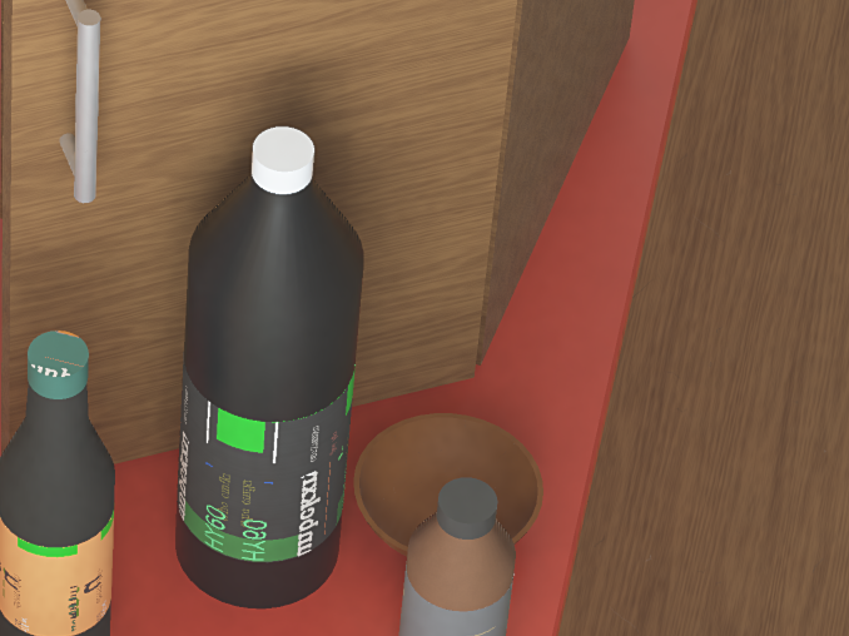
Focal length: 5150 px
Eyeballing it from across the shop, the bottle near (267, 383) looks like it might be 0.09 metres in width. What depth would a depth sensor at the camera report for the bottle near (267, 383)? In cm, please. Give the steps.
Physical size ≈ 8.6 cm
Edges: (183, 363), (353, 371)
Size in the image = √((353 − 183)² + (371 − 363)²) = 170 px
Distance = focal length × physical size ÷ size in the image = 5150 × 8.6 ÷ 170 = 260.5 cm
